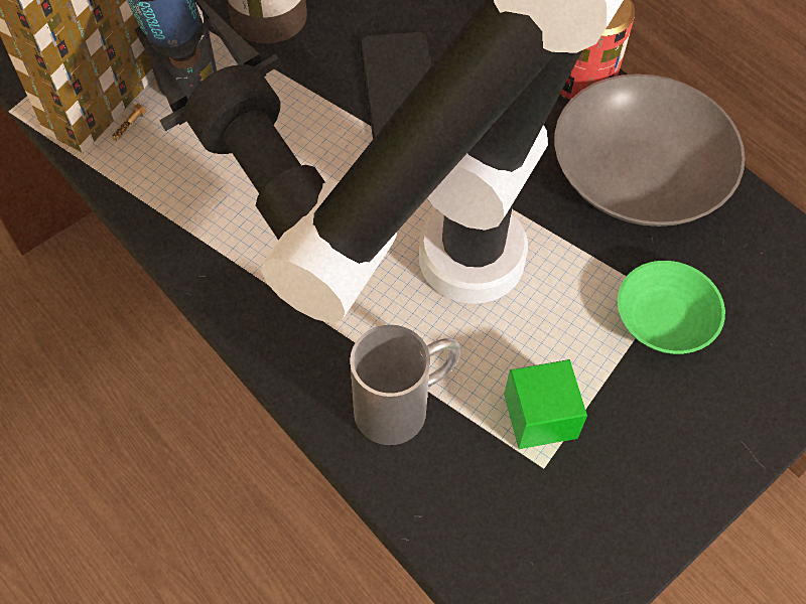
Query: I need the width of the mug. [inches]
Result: 2.8 inches
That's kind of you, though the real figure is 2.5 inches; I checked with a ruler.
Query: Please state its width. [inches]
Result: 2.5 inches
